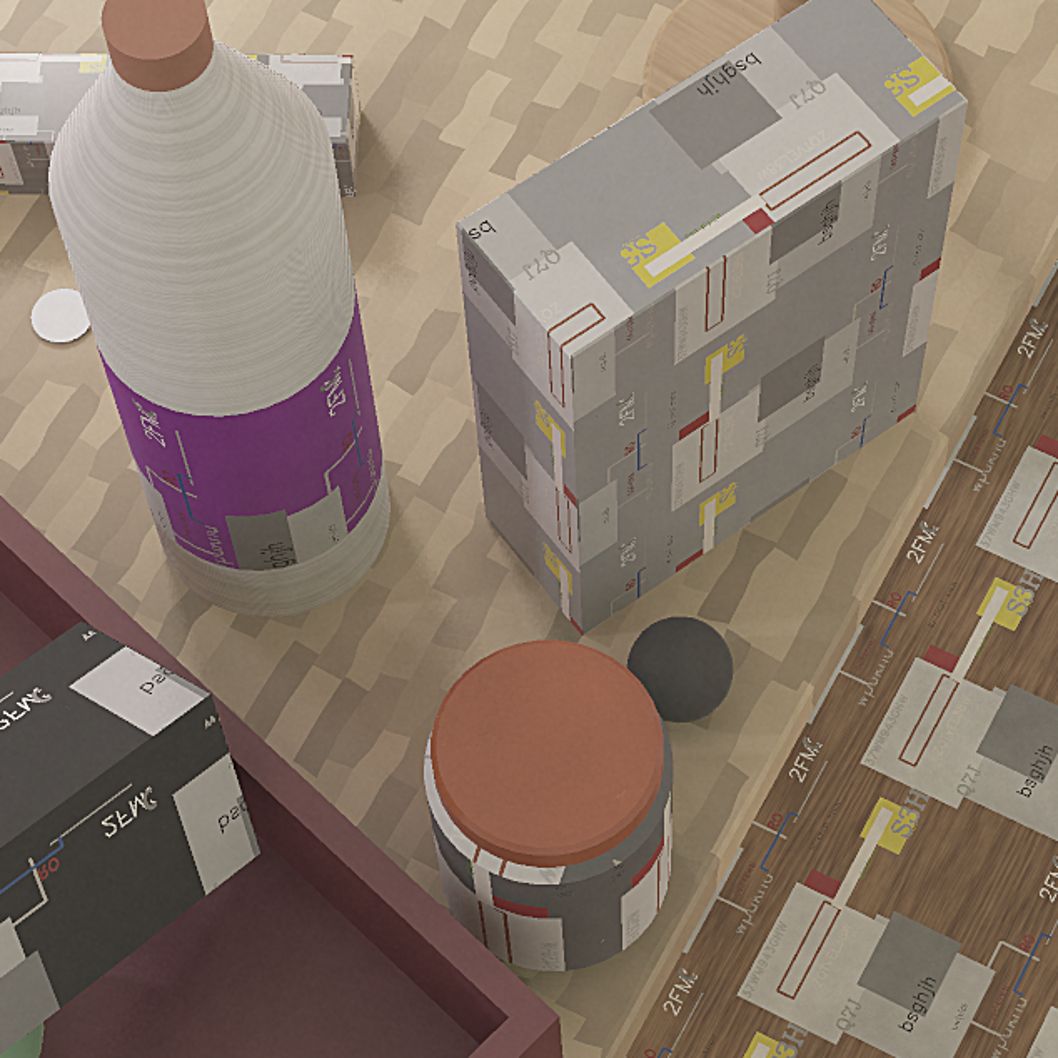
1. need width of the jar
In reality, the jar is 7.9 centimetres wide.
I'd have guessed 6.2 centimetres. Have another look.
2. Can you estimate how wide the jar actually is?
Width-wise, the jar comes in at 7.9 centimetres.
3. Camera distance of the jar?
The camera is separated from the jar by 96.9 centimetres.
